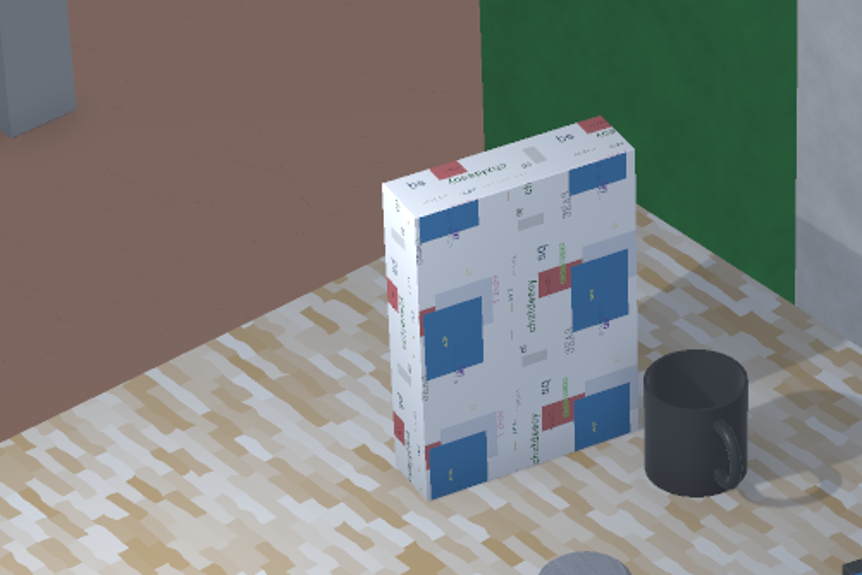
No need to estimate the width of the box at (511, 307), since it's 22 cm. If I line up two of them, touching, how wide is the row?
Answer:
44 cm
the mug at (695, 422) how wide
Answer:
9 cm
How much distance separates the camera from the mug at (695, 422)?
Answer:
447 cm
